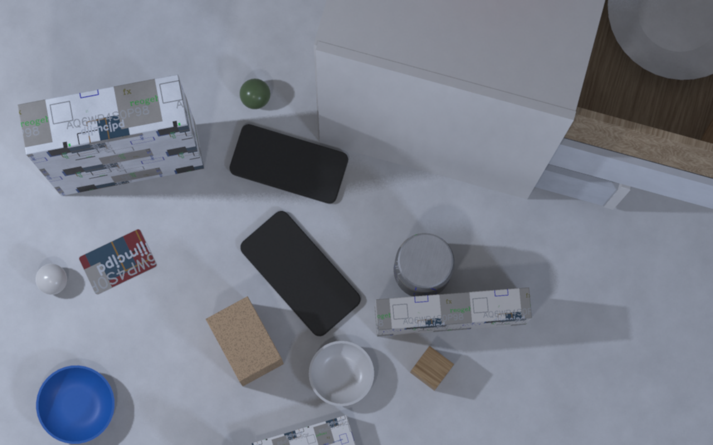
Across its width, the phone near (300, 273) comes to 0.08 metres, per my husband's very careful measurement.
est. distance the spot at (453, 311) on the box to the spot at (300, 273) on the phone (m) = 0.22
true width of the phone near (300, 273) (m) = 0.08
